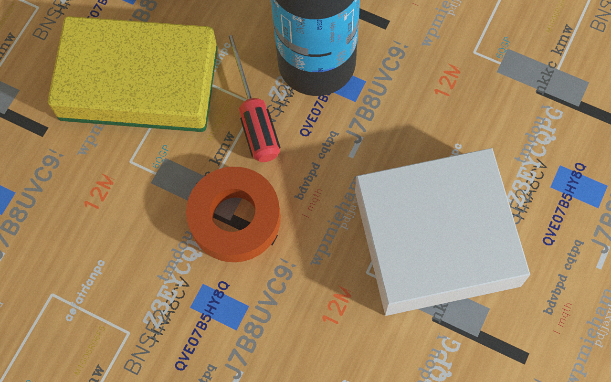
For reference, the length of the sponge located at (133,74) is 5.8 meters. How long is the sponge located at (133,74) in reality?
Roughly 0.116 meters. The 5.8 meters figure must have the wrong number or unit.
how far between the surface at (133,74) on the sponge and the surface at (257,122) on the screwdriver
0.097 meters
